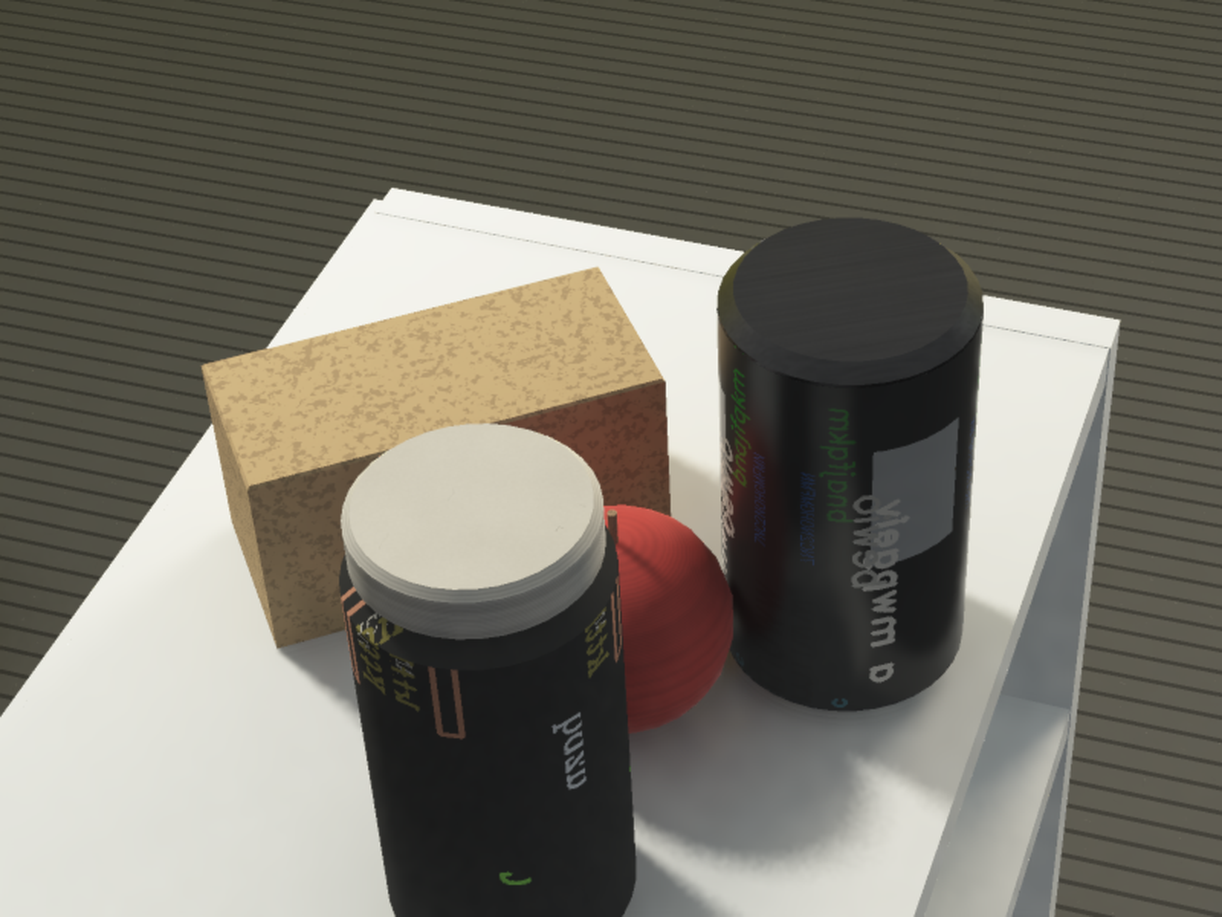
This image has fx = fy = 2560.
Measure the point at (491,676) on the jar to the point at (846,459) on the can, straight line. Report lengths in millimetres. 120
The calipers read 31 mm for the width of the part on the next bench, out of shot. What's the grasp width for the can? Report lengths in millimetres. 65
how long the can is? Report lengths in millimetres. 132
